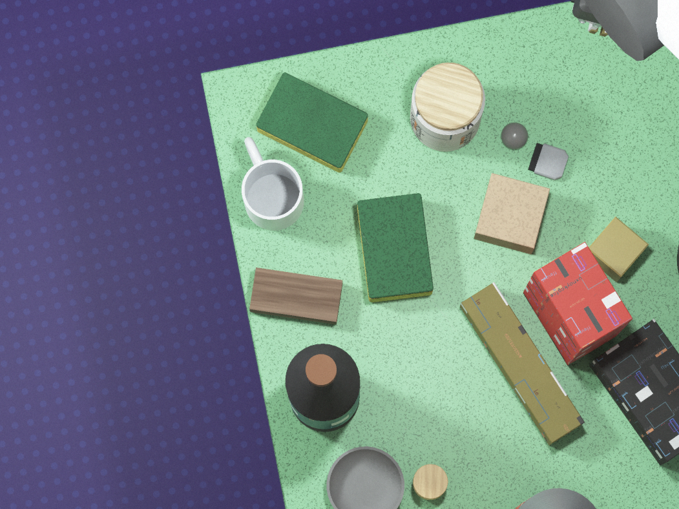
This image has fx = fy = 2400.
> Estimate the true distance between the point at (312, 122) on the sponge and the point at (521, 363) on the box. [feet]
1.1 ft
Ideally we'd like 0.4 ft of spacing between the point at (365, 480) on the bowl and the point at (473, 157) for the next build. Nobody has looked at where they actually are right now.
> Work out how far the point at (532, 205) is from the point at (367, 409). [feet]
0.9 ft
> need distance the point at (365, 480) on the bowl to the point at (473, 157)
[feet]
1.2 ft
